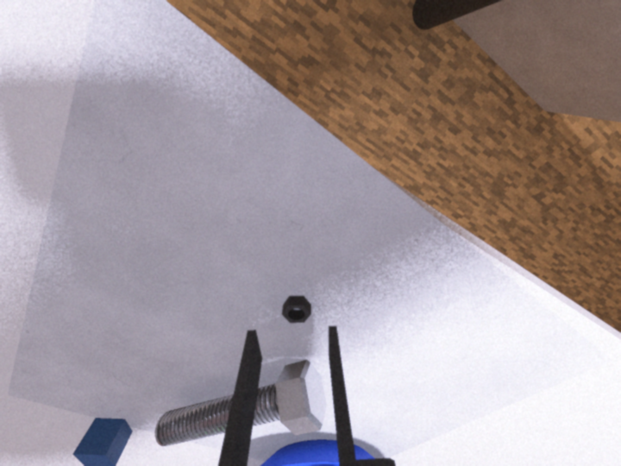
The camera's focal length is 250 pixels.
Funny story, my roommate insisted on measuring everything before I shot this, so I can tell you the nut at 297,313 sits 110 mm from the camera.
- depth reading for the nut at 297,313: 110 mm.
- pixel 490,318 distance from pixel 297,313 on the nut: 88 mm.
